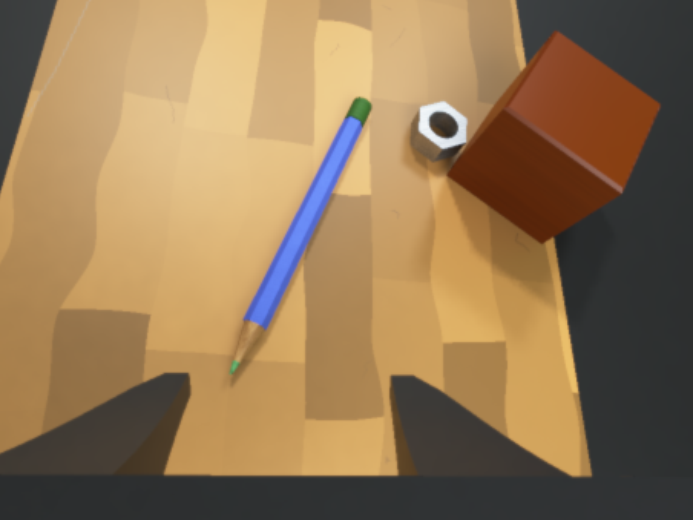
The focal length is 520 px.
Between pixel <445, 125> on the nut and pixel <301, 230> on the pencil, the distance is 10.4 cm.
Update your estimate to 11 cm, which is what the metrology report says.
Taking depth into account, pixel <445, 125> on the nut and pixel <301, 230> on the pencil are 11 cm apart.
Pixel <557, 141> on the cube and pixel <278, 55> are 15.6 cm apart.
